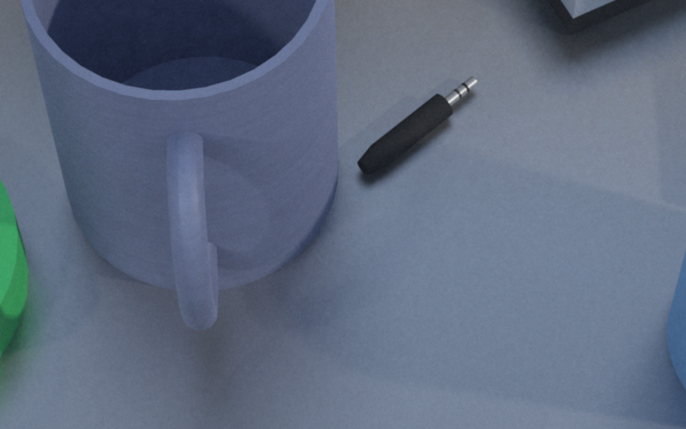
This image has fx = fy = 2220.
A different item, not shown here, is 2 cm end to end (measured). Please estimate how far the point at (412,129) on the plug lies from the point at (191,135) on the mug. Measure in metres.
0.121 m
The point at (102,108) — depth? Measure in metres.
0.604 m
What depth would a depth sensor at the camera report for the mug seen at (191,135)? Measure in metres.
0.606 m
